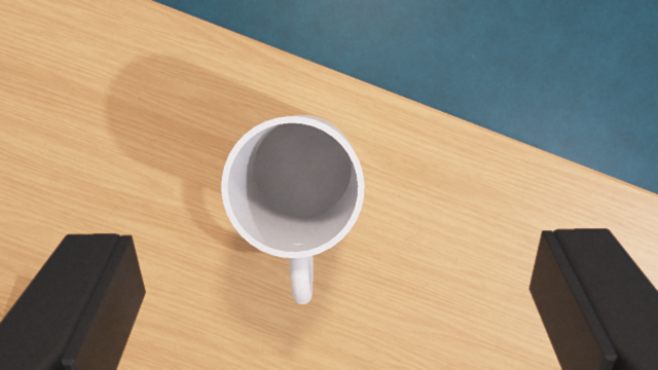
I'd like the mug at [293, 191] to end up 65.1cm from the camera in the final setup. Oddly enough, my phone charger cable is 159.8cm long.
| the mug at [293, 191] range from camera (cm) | 38.4 |
